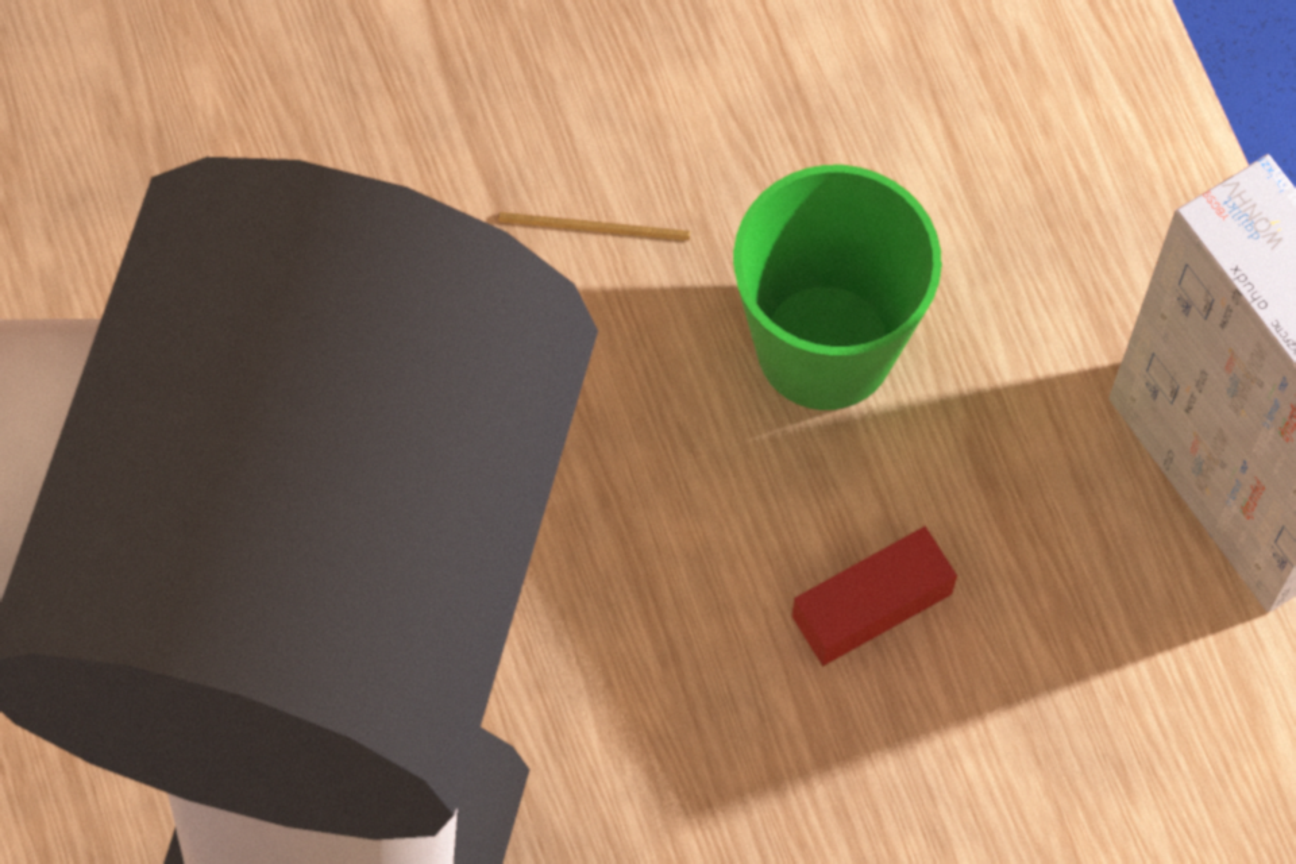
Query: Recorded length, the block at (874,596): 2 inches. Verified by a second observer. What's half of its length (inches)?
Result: 1 inch
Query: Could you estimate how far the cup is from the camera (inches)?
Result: 43.9 inches
